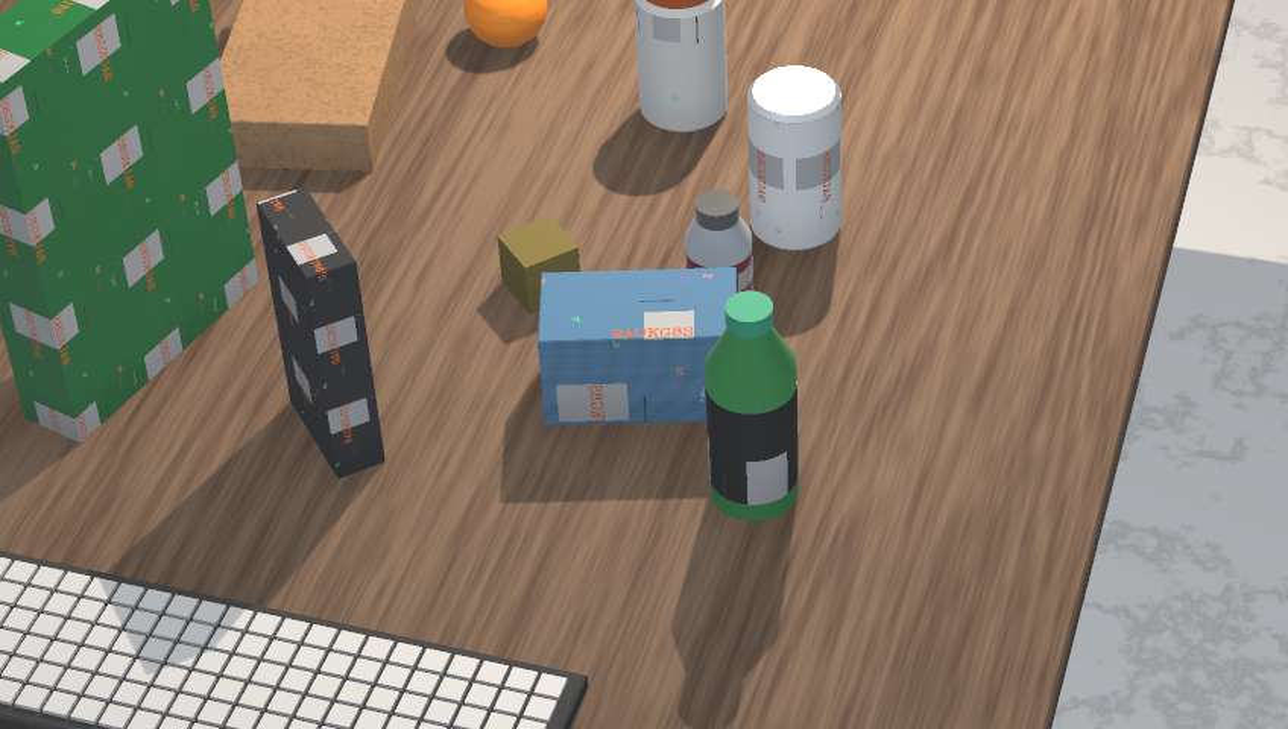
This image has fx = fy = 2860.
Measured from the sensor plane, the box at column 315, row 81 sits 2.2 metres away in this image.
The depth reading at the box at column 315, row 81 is 2.2 metres.
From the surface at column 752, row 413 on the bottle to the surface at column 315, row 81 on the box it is 0.6 metres.
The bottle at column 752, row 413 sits 1.8 metres from the camera.
